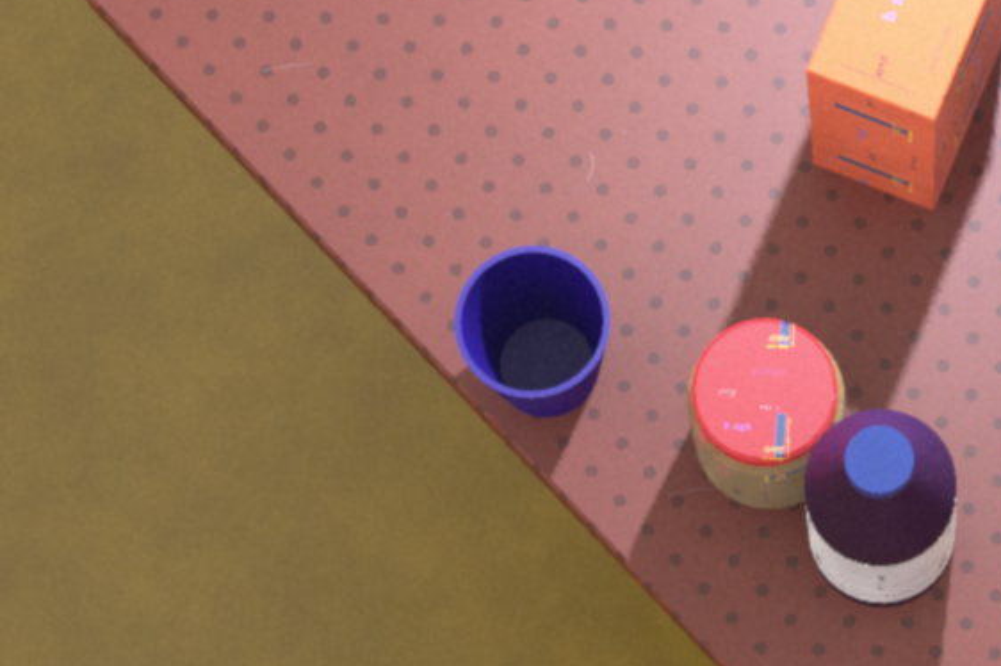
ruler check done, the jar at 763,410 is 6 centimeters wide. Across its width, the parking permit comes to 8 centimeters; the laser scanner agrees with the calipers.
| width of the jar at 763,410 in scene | 6 centimeters |
